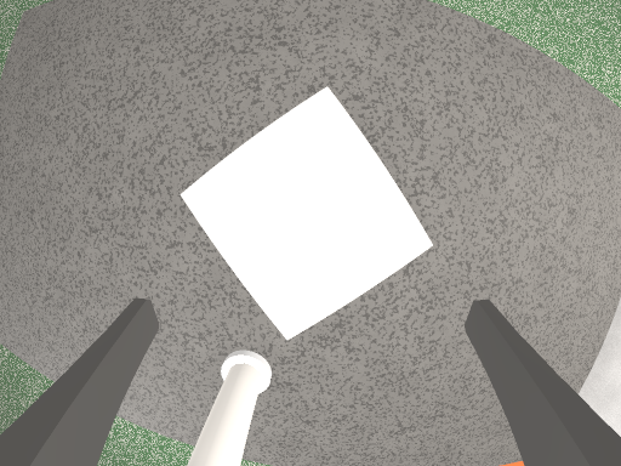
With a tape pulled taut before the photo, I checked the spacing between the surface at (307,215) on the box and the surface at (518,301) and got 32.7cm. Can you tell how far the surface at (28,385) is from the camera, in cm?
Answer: approx. 96.9 centimetres
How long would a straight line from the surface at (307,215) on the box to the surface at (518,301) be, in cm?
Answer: 32.7 centimetres
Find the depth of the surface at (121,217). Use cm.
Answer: approx. 34.1 centimetres
